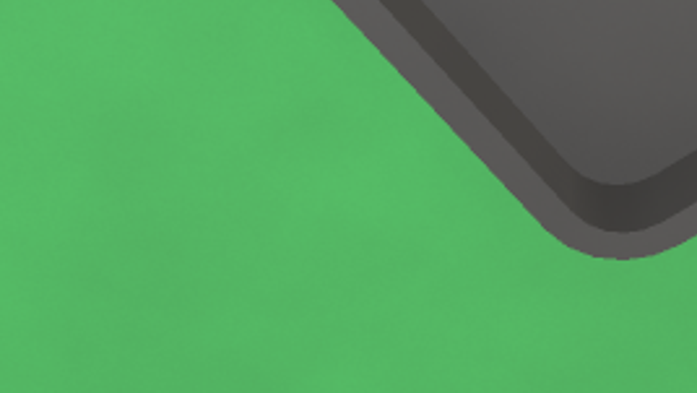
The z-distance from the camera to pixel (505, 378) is 262 millimeters.
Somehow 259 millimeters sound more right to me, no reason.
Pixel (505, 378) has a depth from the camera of 262 millimeters.
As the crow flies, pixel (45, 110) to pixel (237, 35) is 35 millimeters.
